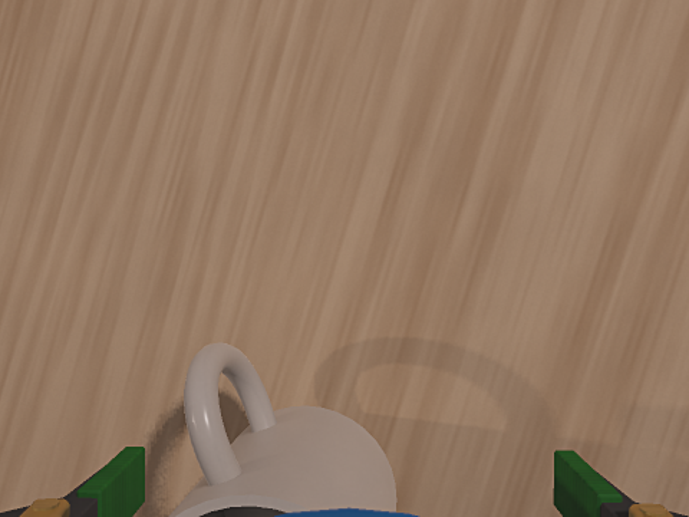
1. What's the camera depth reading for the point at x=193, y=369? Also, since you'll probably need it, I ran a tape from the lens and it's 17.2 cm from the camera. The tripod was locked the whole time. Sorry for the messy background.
17.2 cm
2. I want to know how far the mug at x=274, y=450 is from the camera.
18.2 cm
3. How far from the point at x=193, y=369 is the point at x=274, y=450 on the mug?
3.5 cm
